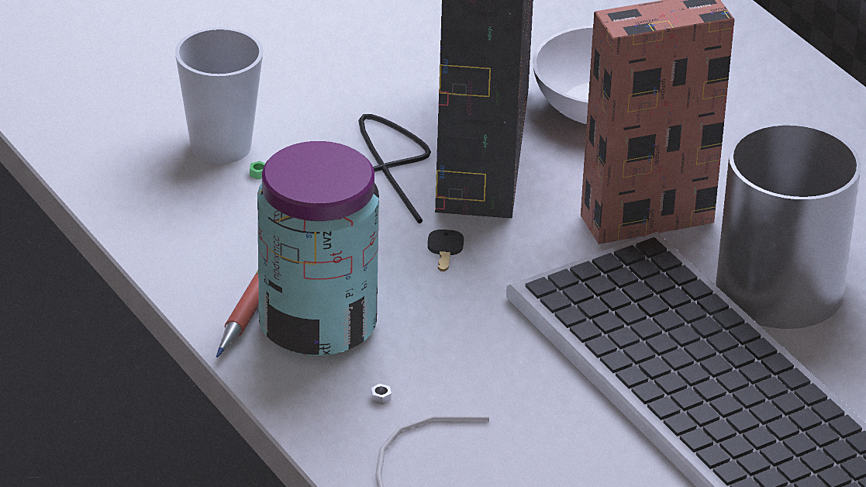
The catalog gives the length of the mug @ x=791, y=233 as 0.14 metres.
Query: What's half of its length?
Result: 0.07 metres
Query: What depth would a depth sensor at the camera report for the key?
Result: 2.17 metres
